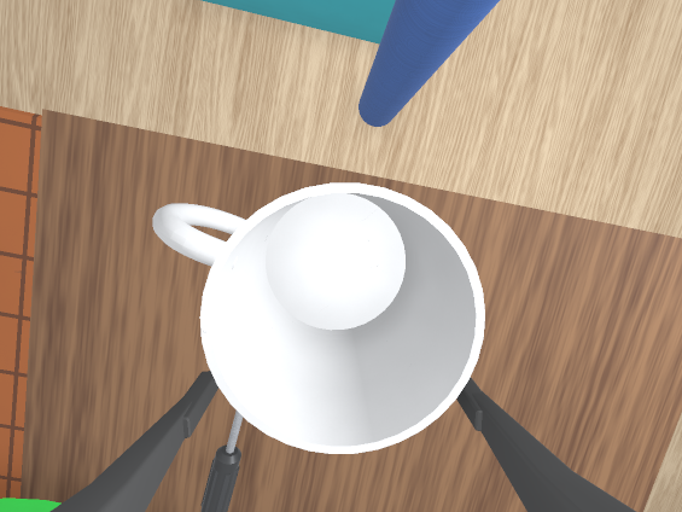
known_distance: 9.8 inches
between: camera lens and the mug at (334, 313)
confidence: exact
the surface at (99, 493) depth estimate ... 3.6 inches
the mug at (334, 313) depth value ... 9.8 inches
